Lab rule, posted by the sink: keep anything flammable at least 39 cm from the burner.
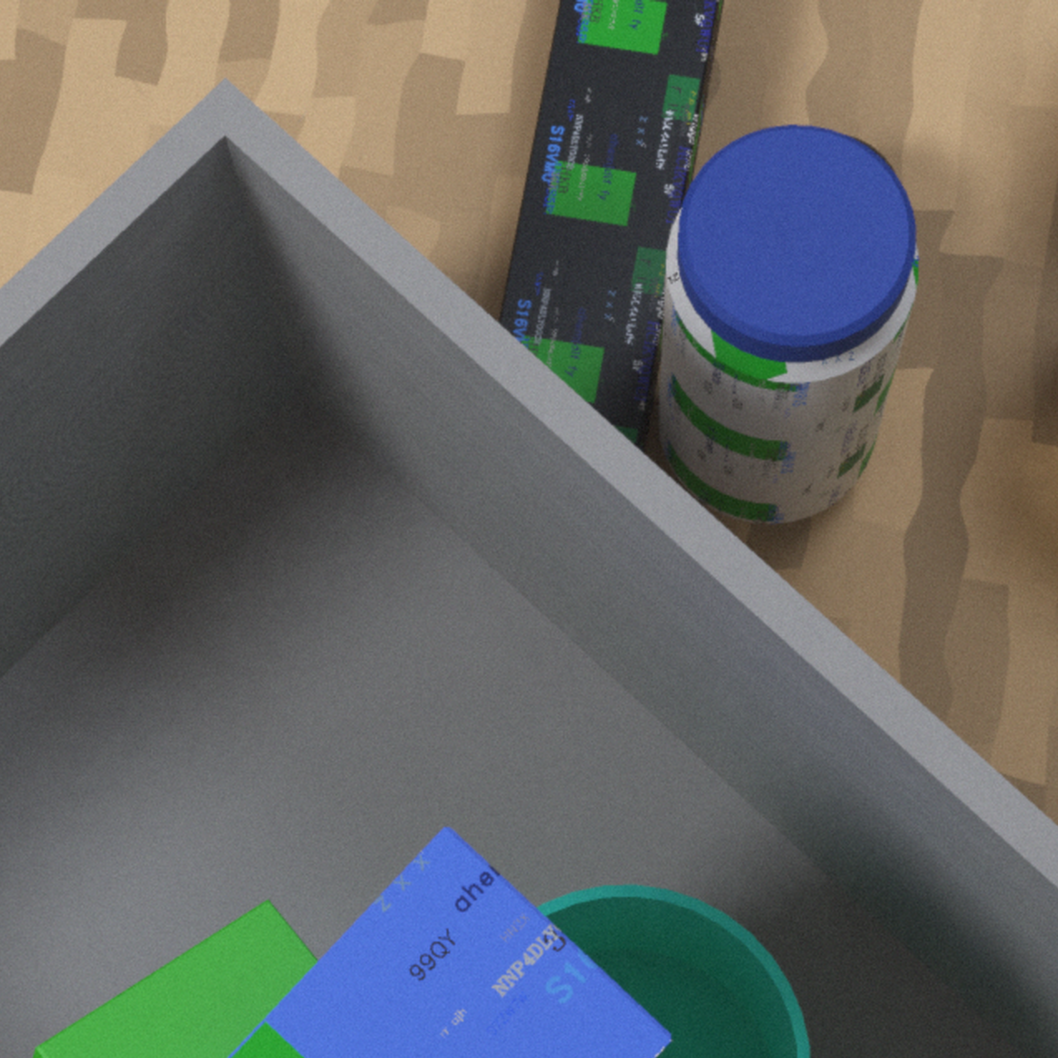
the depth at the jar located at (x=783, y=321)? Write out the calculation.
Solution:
Real size ≈ 5.9 cm
Endpoints: (663, 317), (905, 330)
Size in the image = √((905 - 663)² + (330 - 317)²) = 242 px
Focal length ≈ 2910 px
Depth = focal length × real size / size in the image = 2910 × 5.9 / 242 = 70.9 cm
